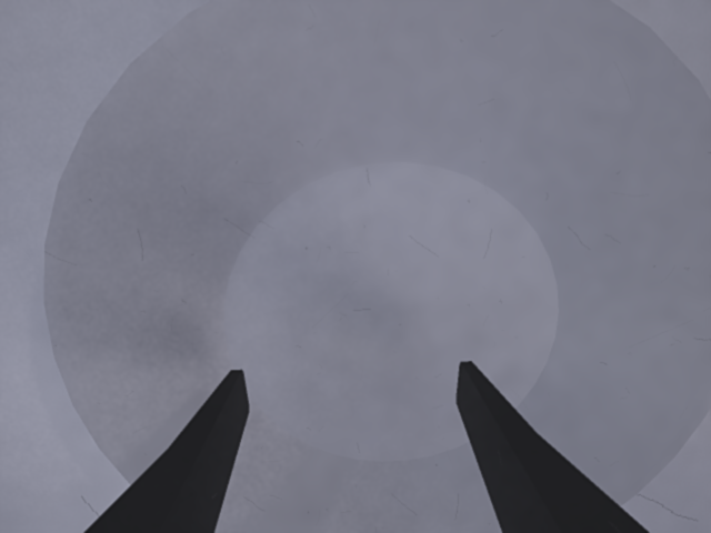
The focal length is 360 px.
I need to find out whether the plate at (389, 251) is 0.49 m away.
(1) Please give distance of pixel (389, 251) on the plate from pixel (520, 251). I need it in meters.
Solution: The distance is about 0.035 m.
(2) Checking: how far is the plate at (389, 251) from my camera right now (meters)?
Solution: That's 0.094 m.
